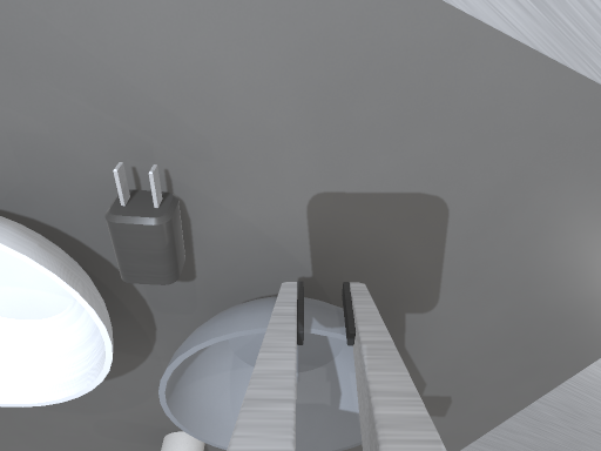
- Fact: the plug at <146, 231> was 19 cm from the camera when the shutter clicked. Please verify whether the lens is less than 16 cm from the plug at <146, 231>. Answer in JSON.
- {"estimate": false}
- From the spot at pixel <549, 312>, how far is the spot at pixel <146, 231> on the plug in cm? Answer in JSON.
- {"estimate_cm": 26}
